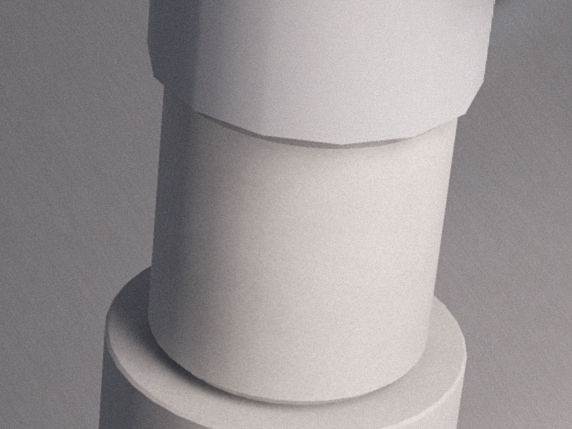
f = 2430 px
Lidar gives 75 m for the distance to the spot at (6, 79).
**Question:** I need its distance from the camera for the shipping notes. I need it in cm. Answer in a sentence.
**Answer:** I think there's been a mix-up: it looks like 75.2 centimeters, not 75 m.

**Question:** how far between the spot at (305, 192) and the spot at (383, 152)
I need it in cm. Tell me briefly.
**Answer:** 1.5 centimeters or so.

